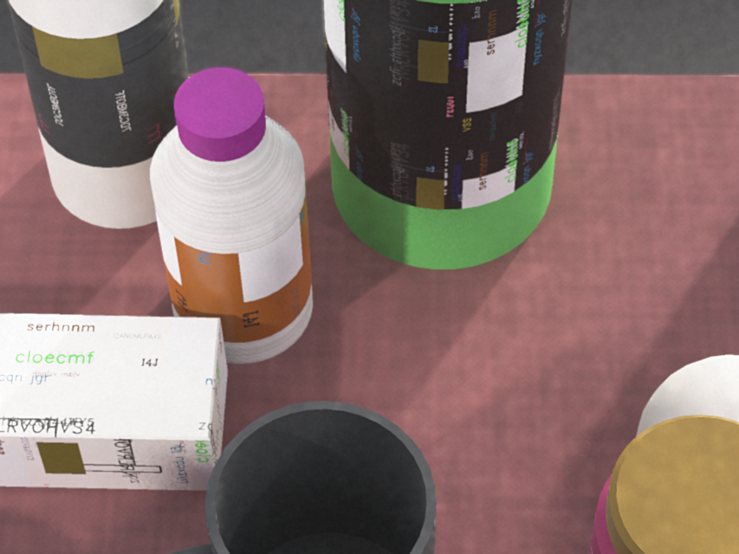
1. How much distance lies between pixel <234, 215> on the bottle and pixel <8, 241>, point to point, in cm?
The straight-line distance between pixel <234, 215> on the bottle and pixel <8, 241> is 14.4 centimetres.
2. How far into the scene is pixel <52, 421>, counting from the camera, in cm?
The camera sees pixel <52, 421> at a depth of 70.3 centimetres.
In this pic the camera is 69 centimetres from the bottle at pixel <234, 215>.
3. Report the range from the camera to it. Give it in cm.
The camera is separated from the bottle at pixel <234, 215> by 69 centimetres.
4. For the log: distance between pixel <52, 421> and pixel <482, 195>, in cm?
Pixel <52, 421> and pixel <482, 195> are 17.8 centimetres apart.
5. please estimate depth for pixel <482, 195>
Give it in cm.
Relative to the camera, pixel <482, 195> sits at a depth of 75 centimetres.
